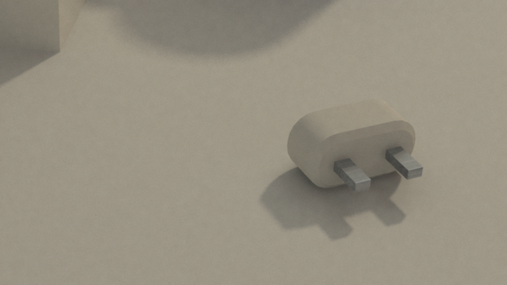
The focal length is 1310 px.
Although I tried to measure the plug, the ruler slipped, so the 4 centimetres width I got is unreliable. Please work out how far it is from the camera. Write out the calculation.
True size ≈ 4.7 cm
Endpoints: (293, 161), (415, 133)
Size in the image = √((415 - 293)² + (161 - 133)²) = 125 px
Depth = focal length · true size / size in the image = 1310 · 4.7 / 125 = 49.3 cm
